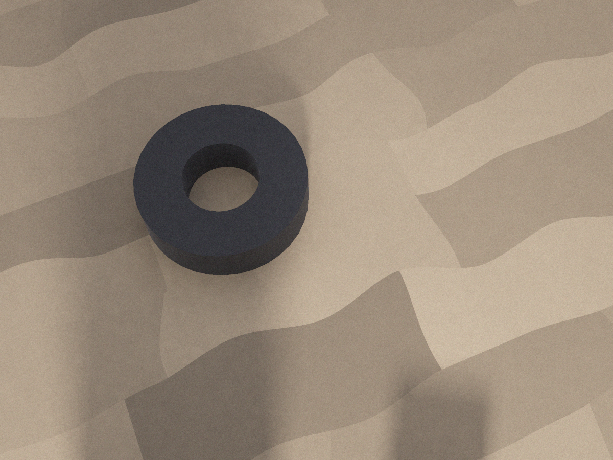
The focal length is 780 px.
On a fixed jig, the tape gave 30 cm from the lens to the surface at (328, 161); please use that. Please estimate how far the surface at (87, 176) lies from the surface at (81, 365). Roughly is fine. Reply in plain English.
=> It comes to 7 cm.
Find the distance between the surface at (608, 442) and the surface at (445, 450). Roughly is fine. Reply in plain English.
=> 5 cm
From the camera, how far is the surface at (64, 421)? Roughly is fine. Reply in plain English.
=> 26 cm from the camera.
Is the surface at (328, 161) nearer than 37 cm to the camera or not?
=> yes
